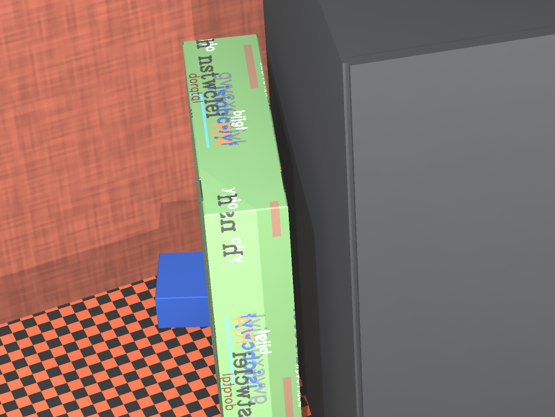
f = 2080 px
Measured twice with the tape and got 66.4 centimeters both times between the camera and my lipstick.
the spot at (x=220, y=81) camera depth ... 141.3 centimeters
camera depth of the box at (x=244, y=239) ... 131.7 centimeters
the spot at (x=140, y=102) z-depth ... 191.3 centimeters
